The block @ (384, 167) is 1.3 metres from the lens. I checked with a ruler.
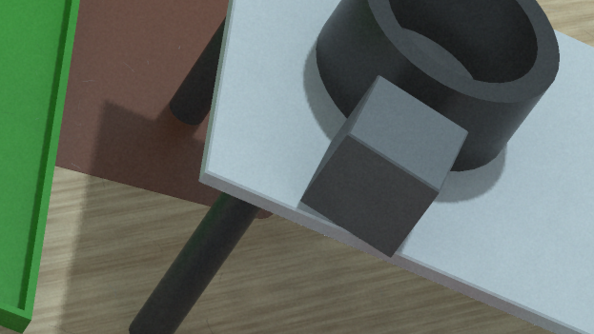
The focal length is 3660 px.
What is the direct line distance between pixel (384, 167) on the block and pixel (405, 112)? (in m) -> 0.03
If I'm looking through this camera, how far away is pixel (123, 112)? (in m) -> 1.47
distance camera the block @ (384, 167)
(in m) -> 1.3
